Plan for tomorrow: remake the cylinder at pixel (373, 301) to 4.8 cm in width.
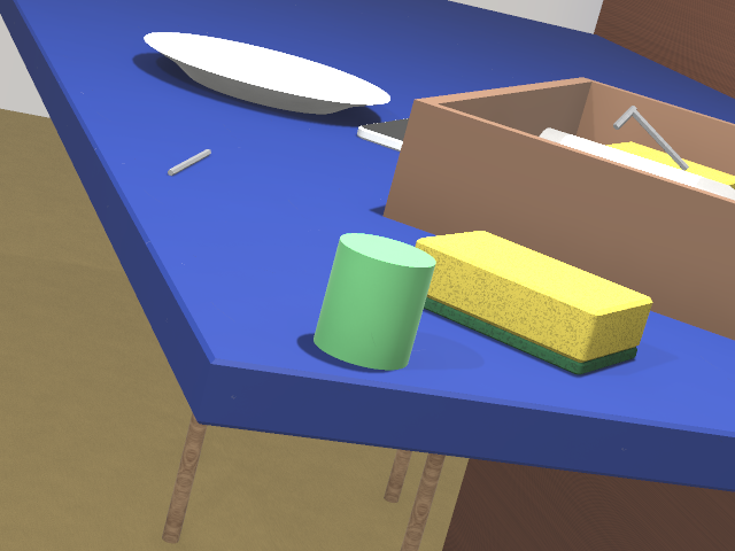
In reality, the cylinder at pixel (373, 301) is 4.3 cm wide.
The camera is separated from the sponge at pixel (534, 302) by 81 cm.
